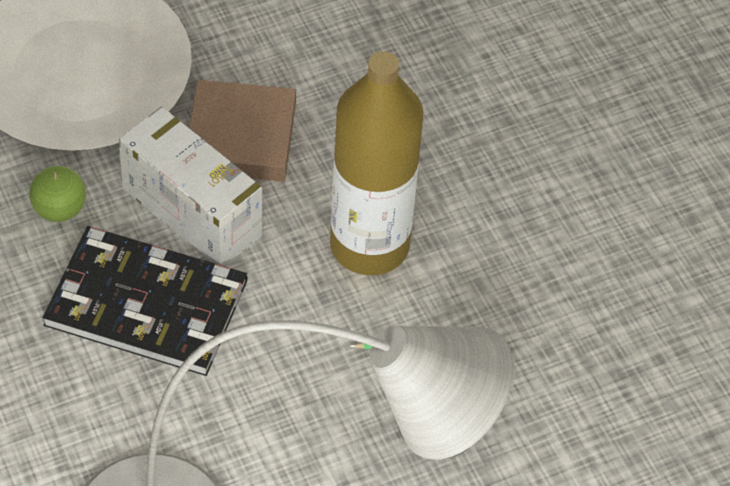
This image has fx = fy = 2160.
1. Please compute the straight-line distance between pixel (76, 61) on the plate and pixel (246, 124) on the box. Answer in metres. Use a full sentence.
In the real scene, pixel (76, 61) on the plate and pixel (246, 124) on the box are separated by 0.23 m, point to point.
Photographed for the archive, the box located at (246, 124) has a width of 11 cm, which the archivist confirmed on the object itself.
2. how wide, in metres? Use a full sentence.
For the box located at (246, 124), the width is 0.11 m.
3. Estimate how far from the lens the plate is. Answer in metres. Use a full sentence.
The plate is at a depth of 2.43 m.
